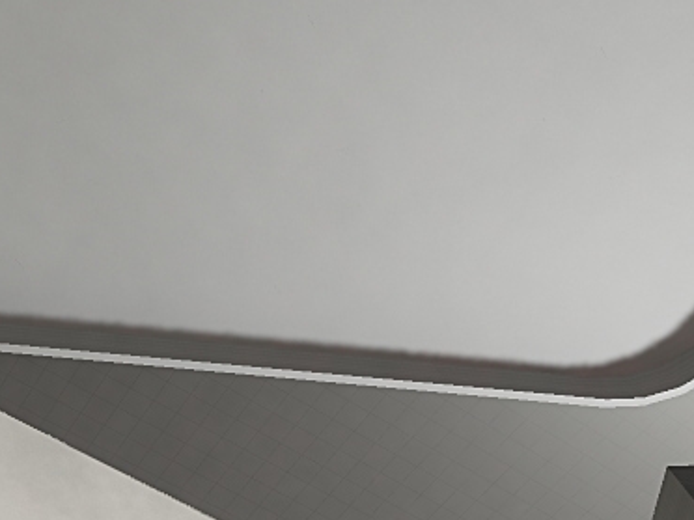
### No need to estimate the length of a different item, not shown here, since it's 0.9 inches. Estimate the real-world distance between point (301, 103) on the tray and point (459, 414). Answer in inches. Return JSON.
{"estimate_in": 5.1}

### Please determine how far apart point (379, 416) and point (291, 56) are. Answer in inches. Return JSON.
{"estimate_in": 5.3}

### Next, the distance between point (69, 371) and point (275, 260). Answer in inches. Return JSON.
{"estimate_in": 3.4}

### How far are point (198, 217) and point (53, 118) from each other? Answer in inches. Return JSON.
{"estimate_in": 2.1}

